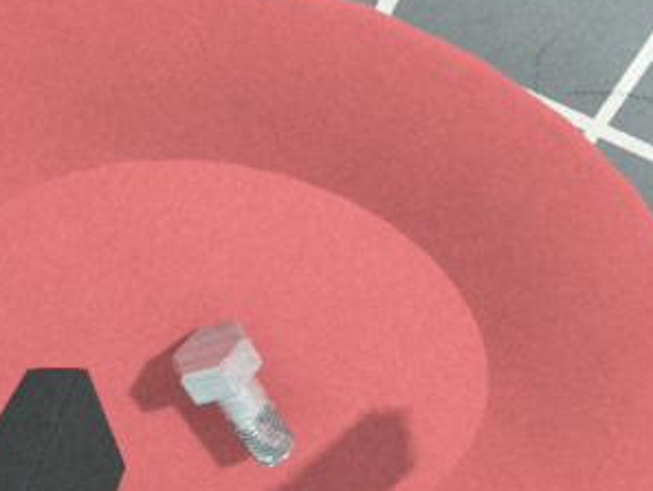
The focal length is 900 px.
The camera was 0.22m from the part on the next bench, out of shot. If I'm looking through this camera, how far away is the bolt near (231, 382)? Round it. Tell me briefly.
Approximately 0.19m.
